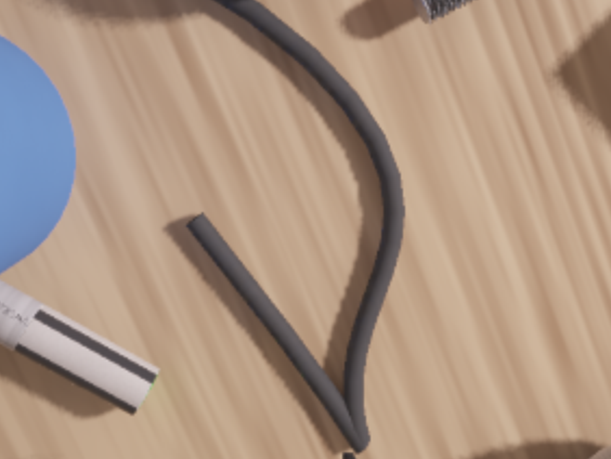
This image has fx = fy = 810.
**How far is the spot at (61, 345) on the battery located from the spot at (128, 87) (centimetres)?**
Somewhere around 6.9 centimeters.

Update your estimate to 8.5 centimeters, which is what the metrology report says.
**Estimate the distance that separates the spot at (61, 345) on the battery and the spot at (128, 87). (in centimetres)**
The answer is 8.5 centimeters.

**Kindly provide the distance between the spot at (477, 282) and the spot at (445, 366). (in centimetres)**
Straight line: 3.2 centimeters.

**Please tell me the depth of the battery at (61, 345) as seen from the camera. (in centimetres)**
That's 25.1 centimeters.

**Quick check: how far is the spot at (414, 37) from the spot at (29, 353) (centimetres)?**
It comes to 16 centimeters.

